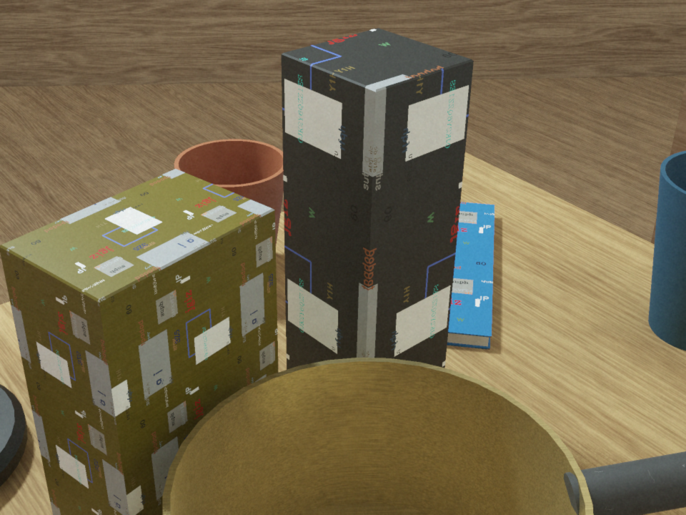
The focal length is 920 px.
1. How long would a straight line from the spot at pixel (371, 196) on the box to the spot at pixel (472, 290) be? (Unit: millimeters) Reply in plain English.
228 mm or so.
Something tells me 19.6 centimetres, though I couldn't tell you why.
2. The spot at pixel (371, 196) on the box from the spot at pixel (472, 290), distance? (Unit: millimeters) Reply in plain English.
Roughly 228 mm.
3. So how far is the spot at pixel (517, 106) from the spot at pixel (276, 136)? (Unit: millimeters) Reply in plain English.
Estimated: 952 mm.
